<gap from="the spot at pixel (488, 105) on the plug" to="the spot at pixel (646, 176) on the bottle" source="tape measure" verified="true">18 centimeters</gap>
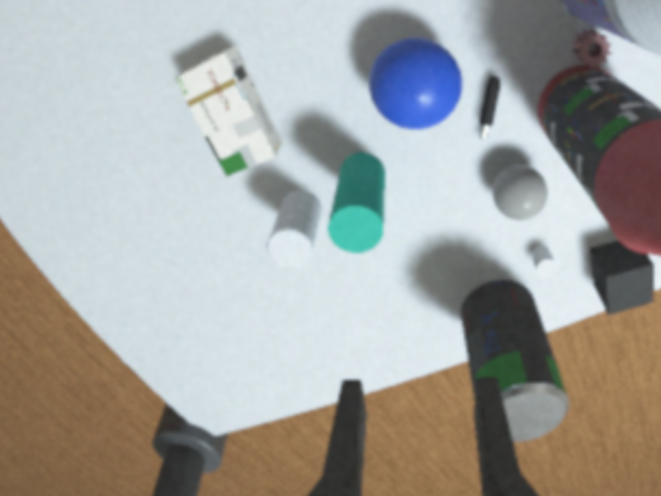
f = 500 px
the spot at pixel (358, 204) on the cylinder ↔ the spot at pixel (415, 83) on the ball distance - 9.4 centimeters
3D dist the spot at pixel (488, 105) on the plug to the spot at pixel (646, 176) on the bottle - 18 centimeters
